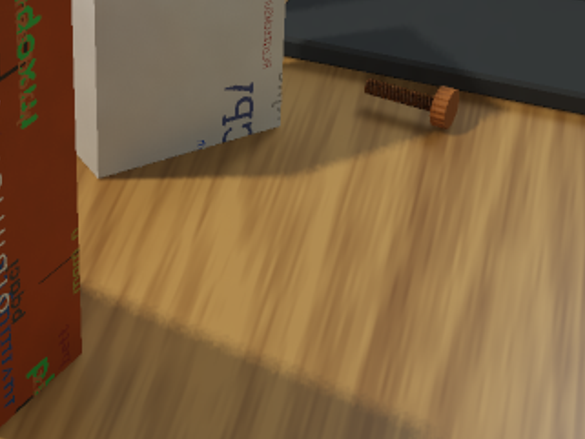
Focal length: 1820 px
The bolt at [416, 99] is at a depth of 33.5 inches.
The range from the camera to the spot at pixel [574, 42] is 35.4 inches.
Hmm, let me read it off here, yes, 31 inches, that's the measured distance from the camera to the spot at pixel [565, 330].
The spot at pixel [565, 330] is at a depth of 31 inches.
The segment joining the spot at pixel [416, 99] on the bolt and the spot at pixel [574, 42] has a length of 4.2 inches.
